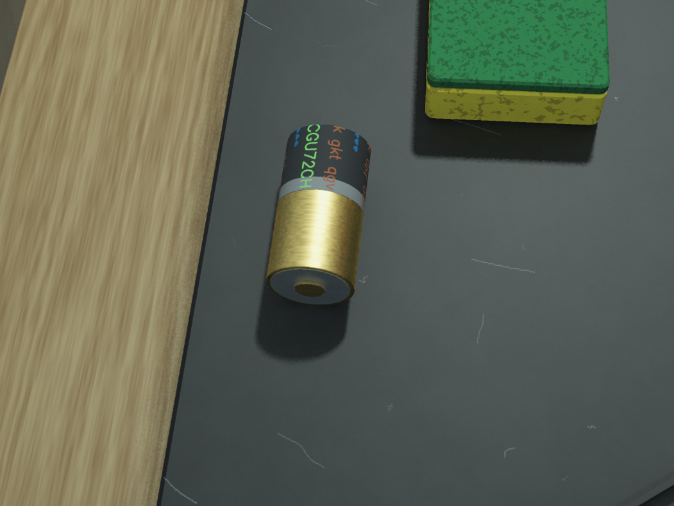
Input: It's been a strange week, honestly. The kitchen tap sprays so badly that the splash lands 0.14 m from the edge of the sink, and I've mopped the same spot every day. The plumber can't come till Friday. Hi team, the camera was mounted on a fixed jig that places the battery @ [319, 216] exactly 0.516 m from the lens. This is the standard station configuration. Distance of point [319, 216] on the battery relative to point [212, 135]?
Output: 0.92 m
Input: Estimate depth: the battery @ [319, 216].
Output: 0.516 m
